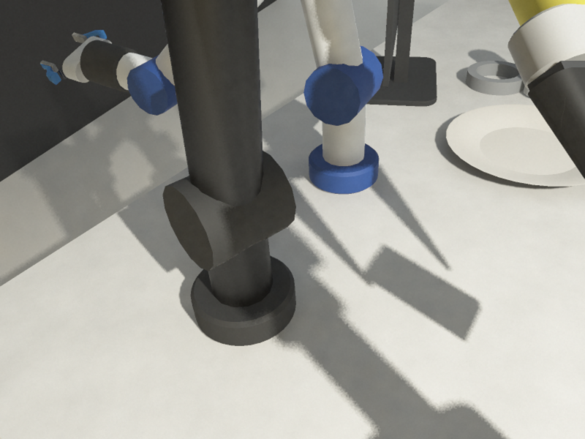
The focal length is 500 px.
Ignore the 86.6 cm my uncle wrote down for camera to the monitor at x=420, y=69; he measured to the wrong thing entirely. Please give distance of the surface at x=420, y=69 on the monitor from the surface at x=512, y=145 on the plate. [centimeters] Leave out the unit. 31.1
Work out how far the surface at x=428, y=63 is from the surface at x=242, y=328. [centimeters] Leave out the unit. 76
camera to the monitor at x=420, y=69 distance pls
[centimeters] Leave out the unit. 99
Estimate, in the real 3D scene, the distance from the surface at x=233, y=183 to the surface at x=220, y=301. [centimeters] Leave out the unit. 14.9
